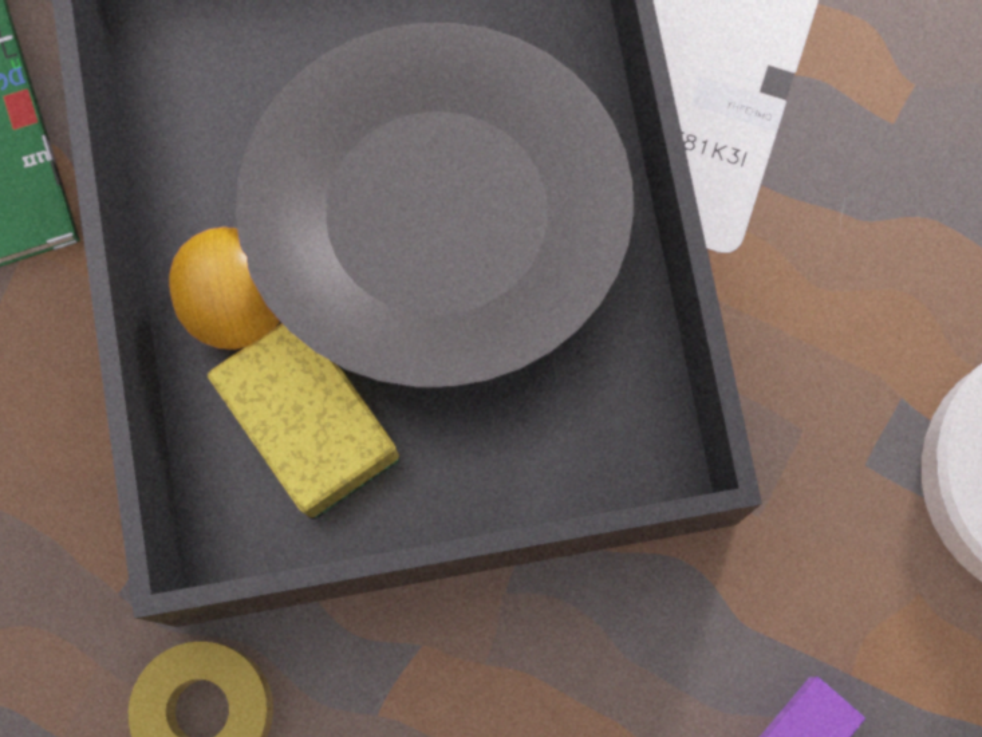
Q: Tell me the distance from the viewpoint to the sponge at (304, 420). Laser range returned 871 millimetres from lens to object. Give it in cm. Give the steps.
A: Depth ≈ 87.1 cm (as stated)
No estimate is needed, so the answer is 87.1 cm.
